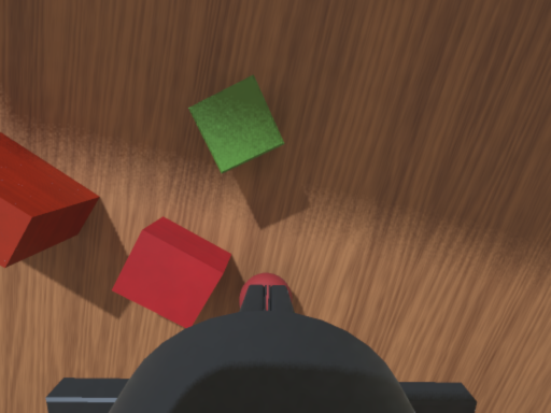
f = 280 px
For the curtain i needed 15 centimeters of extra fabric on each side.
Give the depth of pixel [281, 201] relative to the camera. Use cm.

23 cm.

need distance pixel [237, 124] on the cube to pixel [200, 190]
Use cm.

7.7 cm.

